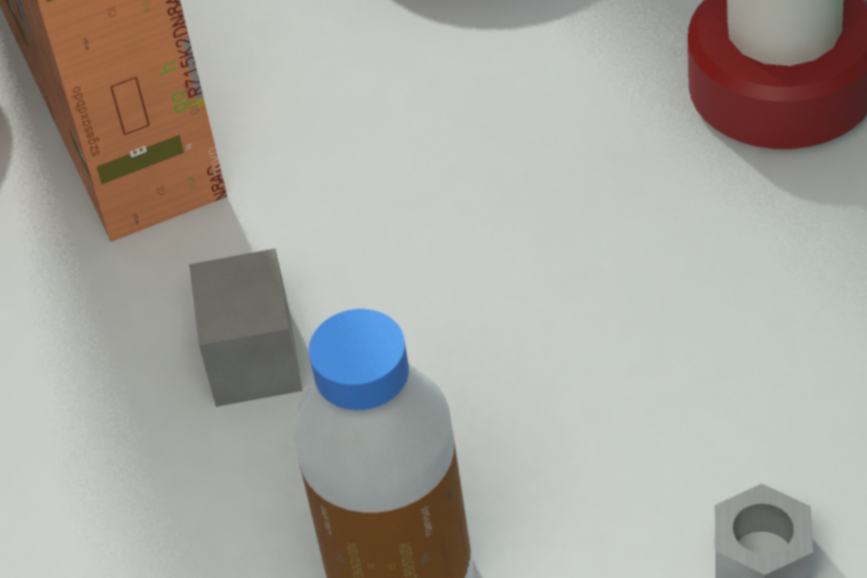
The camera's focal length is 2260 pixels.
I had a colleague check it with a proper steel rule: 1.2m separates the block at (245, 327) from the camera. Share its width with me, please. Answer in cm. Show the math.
Depth ≈ 120.0 cm (from the question)
Edge pixels: (198, 336), (290, 319)
Span in pixels = √((290 - 198)² + (336 - 319)²) = 94 px
Physical span = depth · span in pixels / focal length = 120.0 · 94 / 2260 = 5.0 cm
